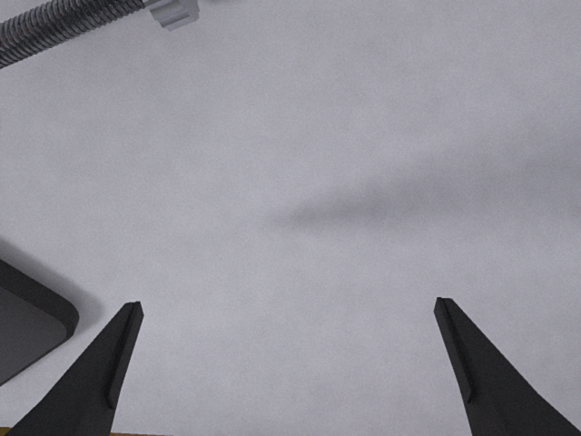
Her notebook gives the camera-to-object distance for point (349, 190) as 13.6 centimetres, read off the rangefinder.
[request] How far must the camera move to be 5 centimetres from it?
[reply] 8.6 centimetres
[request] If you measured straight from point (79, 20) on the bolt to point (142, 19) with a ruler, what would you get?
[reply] 1.6 centimetres
